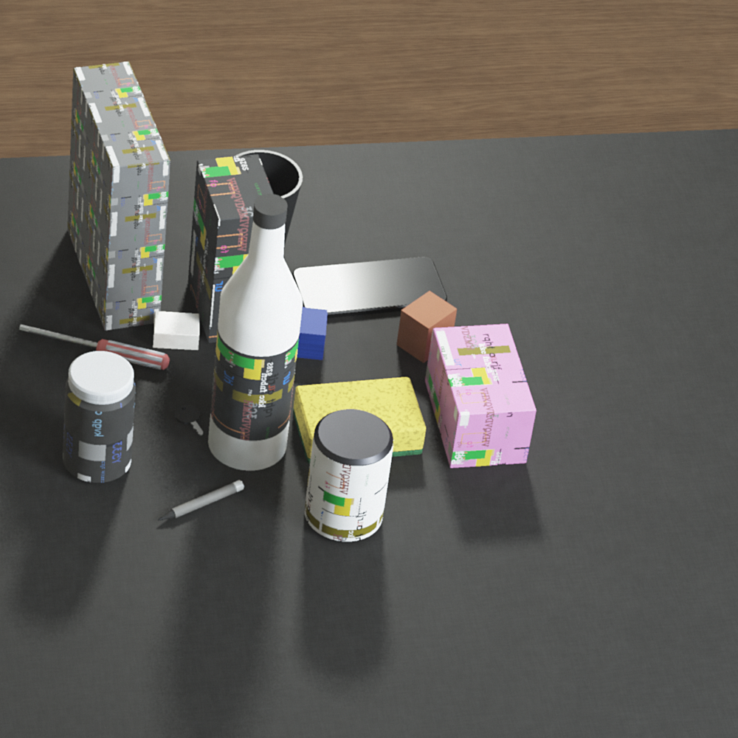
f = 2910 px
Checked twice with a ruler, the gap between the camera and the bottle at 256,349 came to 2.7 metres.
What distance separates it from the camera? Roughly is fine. 2.7 metres
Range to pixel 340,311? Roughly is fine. 3 metres
